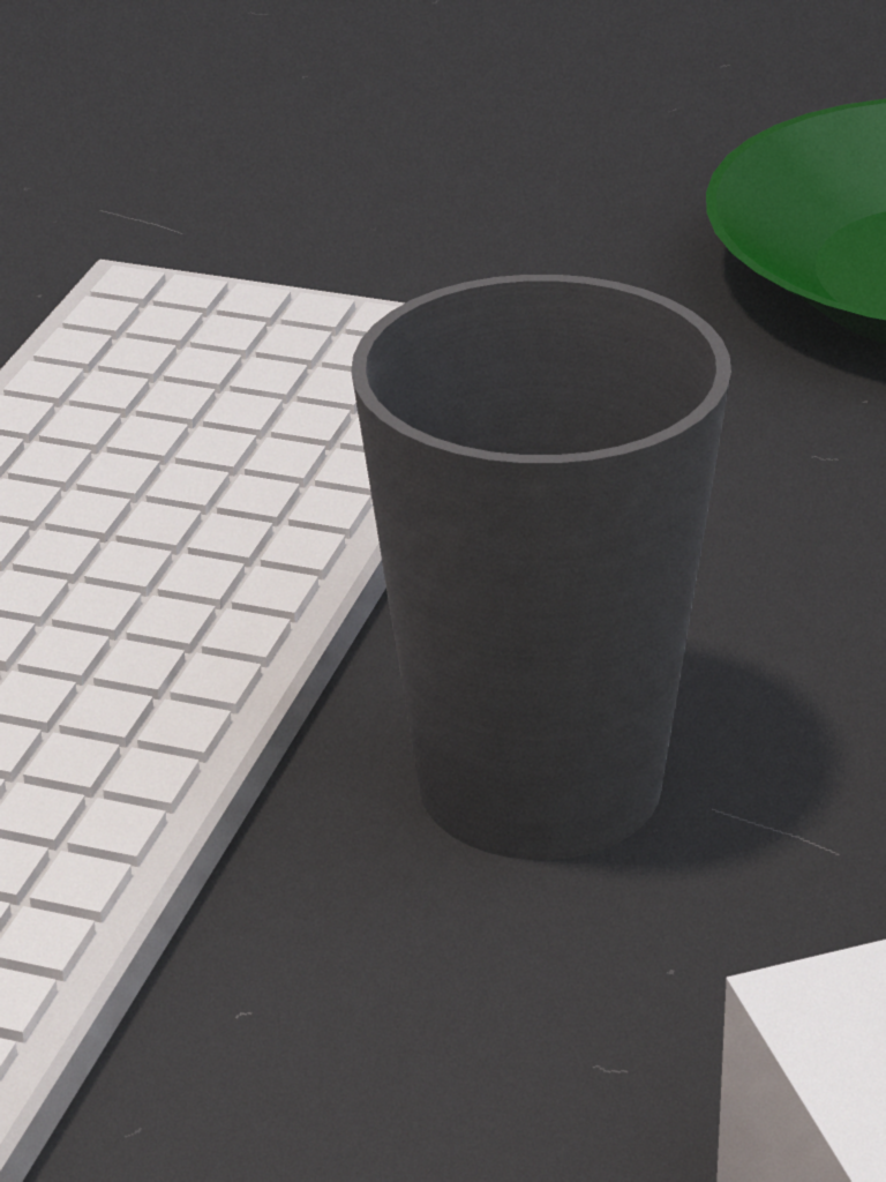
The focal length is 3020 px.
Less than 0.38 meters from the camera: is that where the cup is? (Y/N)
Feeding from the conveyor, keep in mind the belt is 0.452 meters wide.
N.
